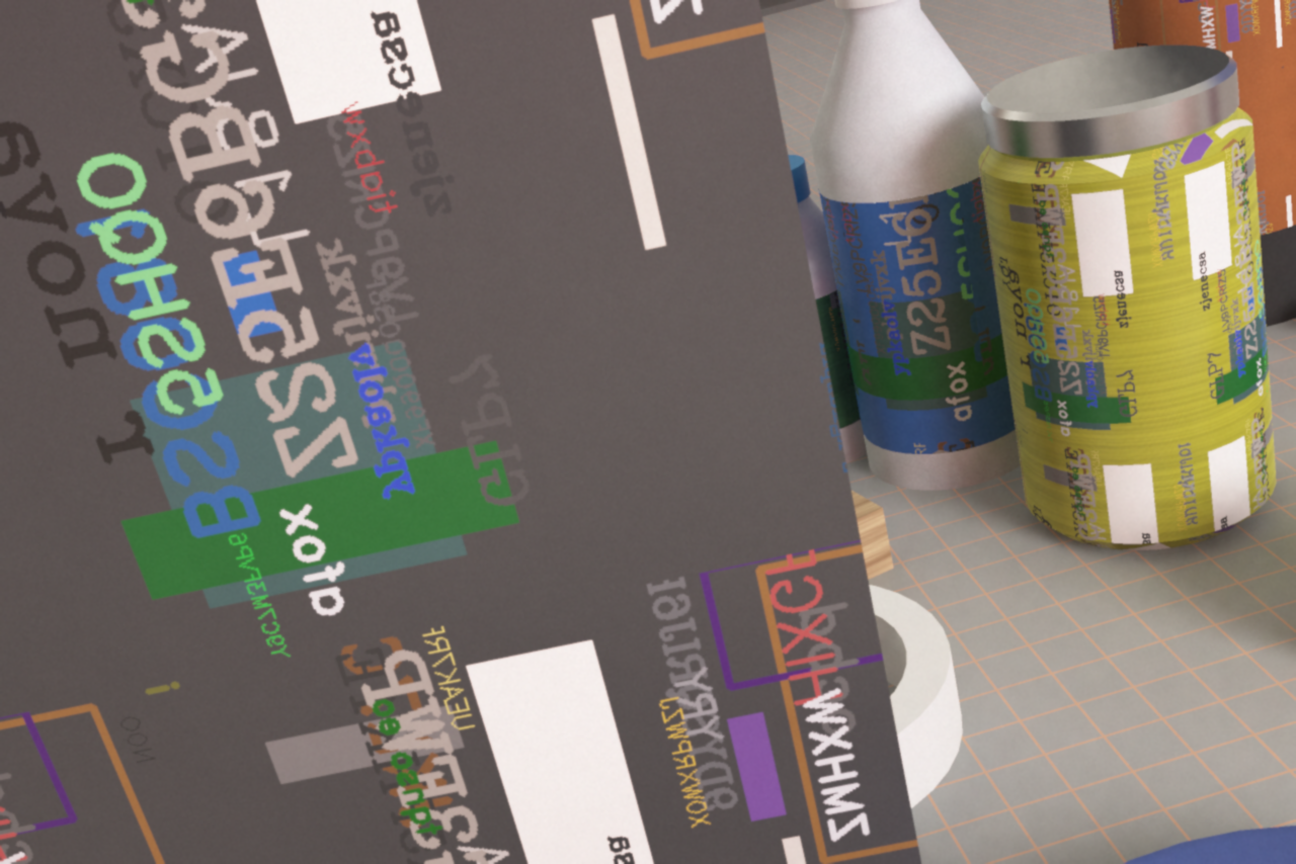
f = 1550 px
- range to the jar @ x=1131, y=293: 0.461 m.
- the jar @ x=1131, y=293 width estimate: 0.079 m.
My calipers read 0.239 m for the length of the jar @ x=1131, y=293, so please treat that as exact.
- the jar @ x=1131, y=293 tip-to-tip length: 0.239 m.
